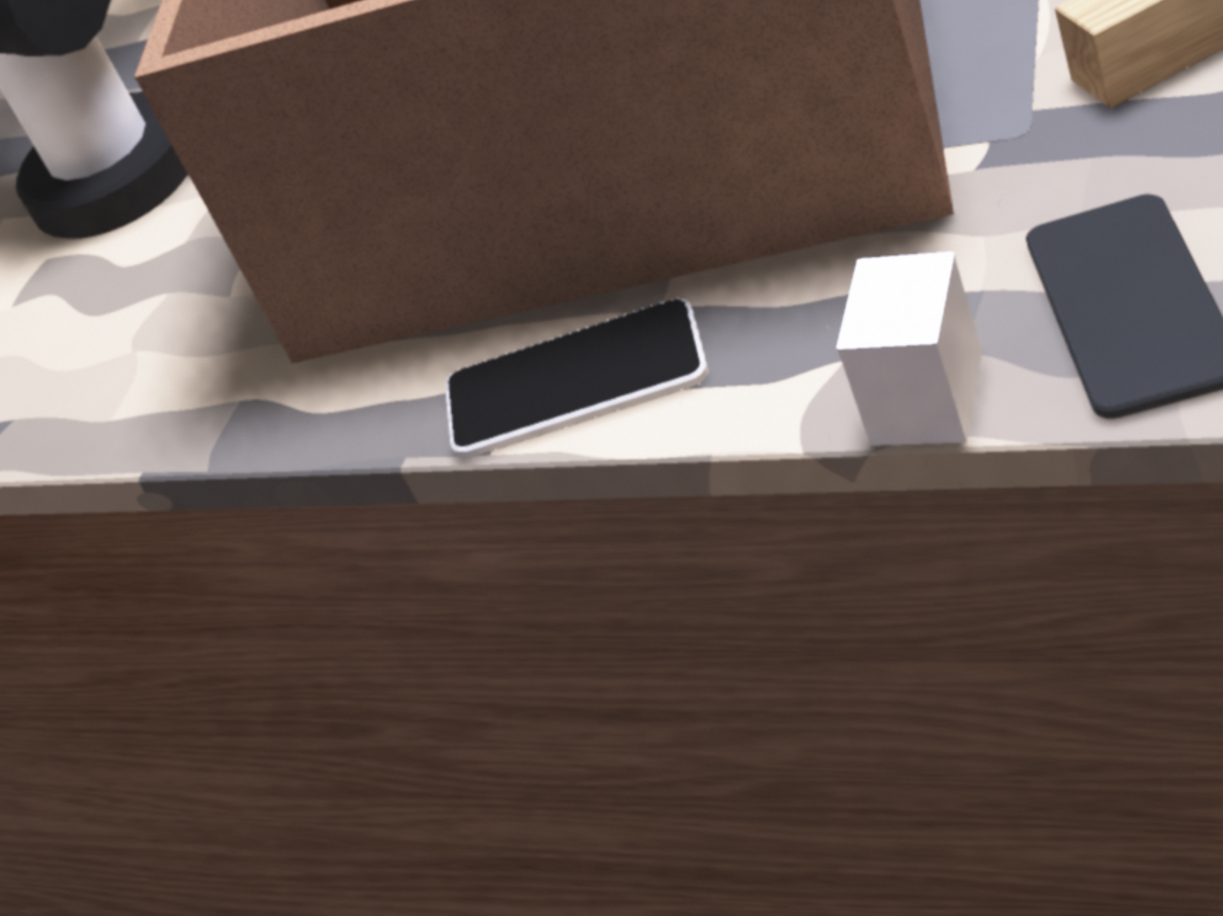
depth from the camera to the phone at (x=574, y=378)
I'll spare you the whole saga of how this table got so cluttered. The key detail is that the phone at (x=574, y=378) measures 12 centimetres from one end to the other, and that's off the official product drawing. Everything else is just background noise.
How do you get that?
Real size ≈ 12.0 cm, as given
Edge pixels: (448, 417), (699, 337)
Size in pixels = √((699 − 448)² + (417 − 337)²) = 263 px
Focal length ≈ 2080 px
Depth = focal length × real size / size in pixels = 2080 × 12.0 / 263 = 94.9 cm
